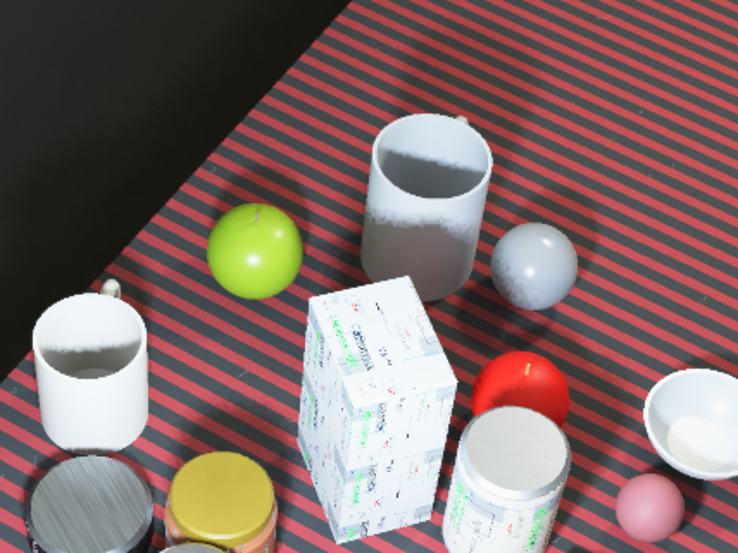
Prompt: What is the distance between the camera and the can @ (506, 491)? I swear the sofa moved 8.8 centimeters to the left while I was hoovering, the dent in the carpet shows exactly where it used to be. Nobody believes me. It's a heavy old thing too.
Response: 116 centimeters.

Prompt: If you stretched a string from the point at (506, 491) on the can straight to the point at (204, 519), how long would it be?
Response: 19 centimeters.

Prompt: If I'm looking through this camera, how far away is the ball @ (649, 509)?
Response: 123 centimeters.

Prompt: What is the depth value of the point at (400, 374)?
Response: 114 centimeters.

